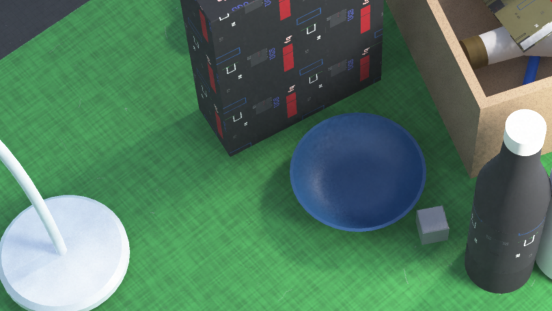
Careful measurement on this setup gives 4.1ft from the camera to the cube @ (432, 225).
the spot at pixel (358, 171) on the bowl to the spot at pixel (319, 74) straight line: 0.3ft
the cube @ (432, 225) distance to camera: 4.1ft
